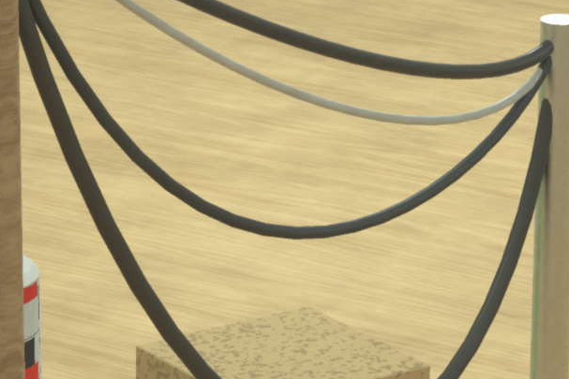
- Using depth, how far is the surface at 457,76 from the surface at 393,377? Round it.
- 0.4 m
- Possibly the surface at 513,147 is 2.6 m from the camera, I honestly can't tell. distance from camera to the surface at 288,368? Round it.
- 1.9 m
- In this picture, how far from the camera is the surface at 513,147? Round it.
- 2.4 m
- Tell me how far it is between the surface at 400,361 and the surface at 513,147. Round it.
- 0.5 m
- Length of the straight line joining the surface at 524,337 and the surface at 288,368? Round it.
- 0.2 m
